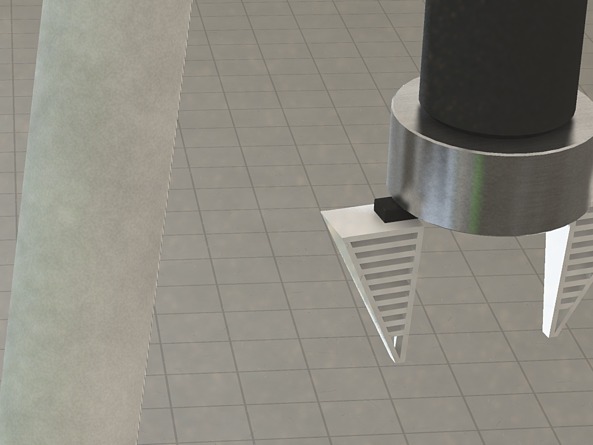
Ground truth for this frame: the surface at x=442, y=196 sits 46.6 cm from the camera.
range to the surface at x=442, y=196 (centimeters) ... 46.6
